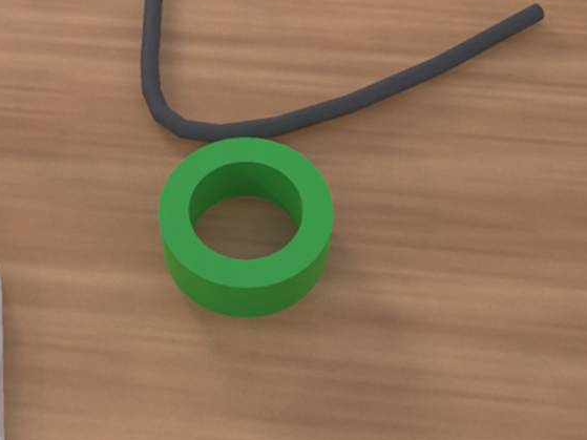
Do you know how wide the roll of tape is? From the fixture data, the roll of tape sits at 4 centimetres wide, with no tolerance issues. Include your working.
Physical size = 4.0 cm (from the question)
Answer: 4.0 cm
